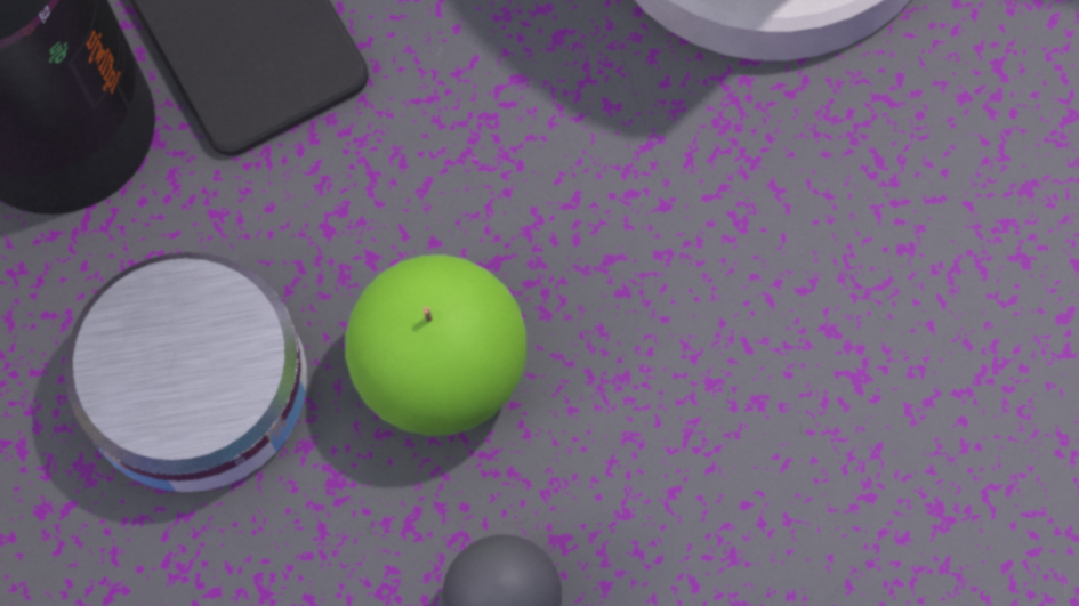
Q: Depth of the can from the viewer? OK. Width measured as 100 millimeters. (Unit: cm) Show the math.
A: Actual size ≈ 10.0 cm (as stated)
Edge pixels: (89, 437), (284, 307)
Size in pixels = √((284 − 89)² + (437 − 307)²) = 234 px
Focal length ≈ 2510 px
Distance from the camera = focal length × actual size / size in pixels = 2510 × 10.0 / 234 = 107.3 cm
